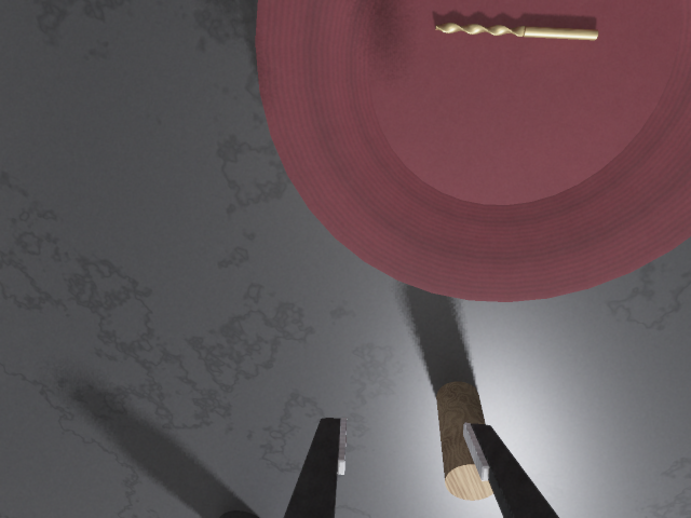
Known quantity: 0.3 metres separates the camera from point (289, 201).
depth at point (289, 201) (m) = 0.3
